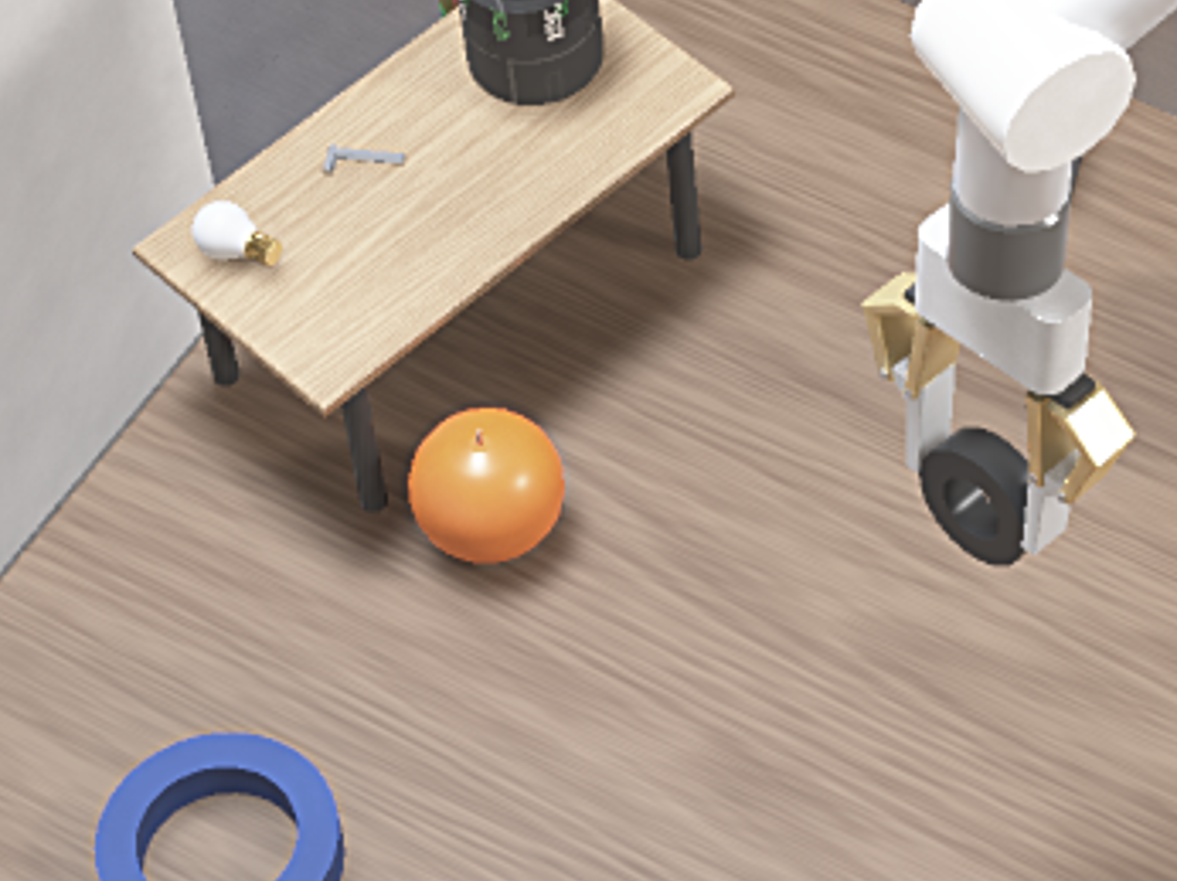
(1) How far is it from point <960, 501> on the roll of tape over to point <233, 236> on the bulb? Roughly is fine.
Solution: I get 44 cm.
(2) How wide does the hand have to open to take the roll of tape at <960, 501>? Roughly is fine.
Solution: 5 cm, roughly.
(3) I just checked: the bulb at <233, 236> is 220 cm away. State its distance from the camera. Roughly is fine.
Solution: According to the information above, 220 cm.
